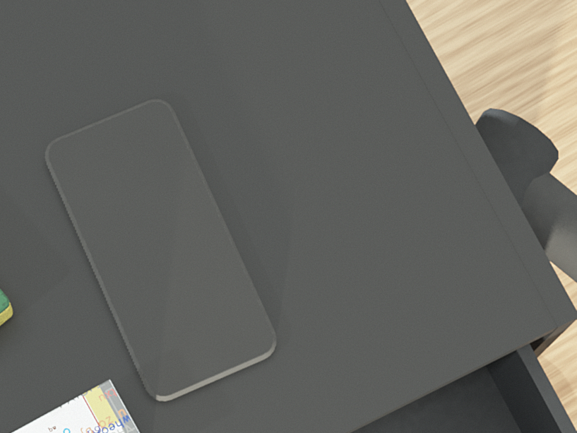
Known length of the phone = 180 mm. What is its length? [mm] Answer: 180
